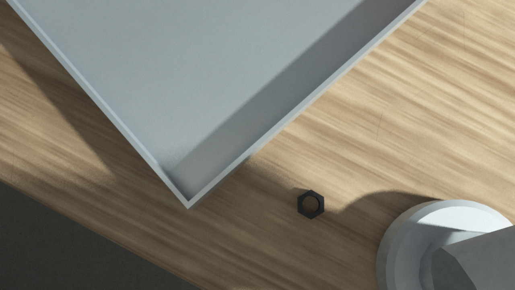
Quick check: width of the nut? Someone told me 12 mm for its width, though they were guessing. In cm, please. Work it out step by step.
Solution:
Depth ≈ 35.2 cm
Endpoints: (297, 204), (324, 204)
Size in pixels = 324 - 297 = 27 px
Focal length ≈ 570 px
True size = depth * size in pixels / focal length = 35.2 * 27 / 570 = 1.7 cm
